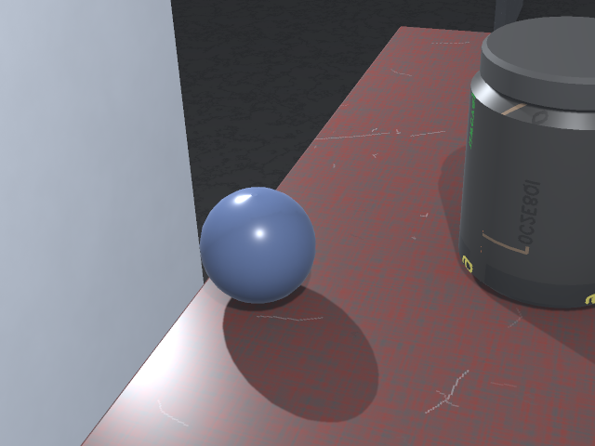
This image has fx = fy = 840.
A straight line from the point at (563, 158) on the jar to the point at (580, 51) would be 48 mm long.
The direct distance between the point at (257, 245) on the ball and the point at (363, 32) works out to 2824 mm.
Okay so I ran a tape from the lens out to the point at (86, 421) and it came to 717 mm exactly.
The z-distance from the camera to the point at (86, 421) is 717 mm.
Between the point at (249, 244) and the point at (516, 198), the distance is 107 mm.
